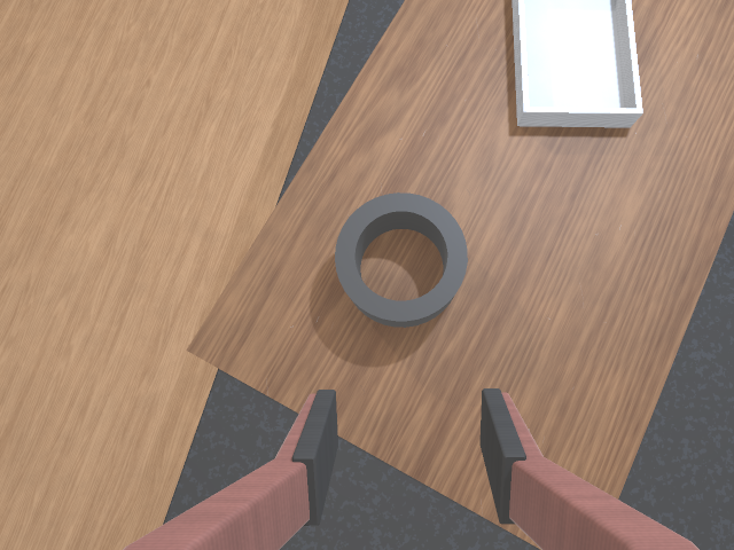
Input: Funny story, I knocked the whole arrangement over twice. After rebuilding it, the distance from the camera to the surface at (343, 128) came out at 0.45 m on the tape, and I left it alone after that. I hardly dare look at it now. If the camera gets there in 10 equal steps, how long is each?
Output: 0.045 m
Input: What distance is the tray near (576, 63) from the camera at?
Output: about 0.442 m
